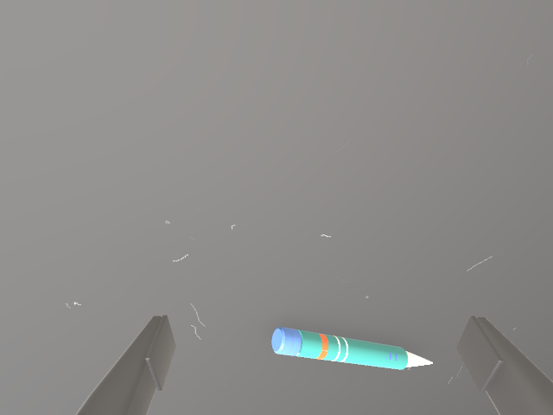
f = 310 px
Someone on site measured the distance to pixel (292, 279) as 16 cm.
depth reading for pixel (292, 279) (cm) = 16
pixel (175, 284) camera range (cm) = 14.8
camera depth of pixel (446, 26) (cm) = 9.9
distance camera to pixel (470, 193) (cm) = 14.4
